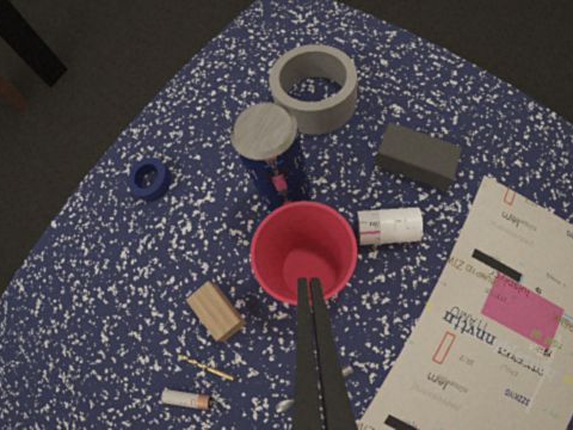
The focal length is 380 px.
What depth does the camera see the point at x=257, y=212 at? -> 412 millimetres
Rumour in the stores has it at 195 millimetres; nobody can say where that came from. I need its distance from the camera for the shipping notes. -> 412 millimetres
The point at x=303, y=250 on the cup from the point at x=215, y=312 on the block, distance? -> 107 millimetres
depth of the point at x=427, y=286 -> 359 millimetres
